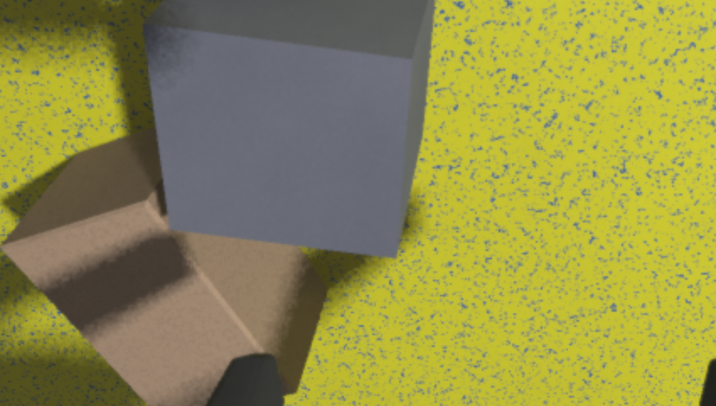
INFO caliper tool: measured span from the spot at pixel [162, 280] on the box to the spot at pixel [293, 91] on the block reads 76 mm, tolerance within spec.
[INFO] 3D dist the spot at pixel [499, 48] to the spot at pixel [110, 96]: 110 mm
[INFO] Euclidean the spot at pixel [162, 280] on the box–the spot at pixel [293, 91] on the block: 76 mm
